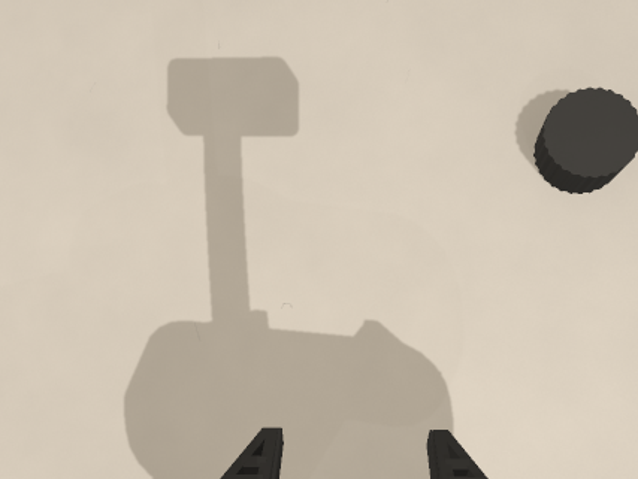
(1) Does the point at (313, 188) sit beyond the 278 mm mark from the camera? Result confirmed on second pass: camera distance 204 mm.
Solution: No
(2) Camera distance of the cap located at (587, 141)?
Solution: 165 mm
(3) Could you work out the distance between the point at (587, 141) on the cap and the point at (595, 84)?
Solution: 35 mm
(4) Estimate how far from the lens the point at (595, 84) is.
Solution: 187 mm
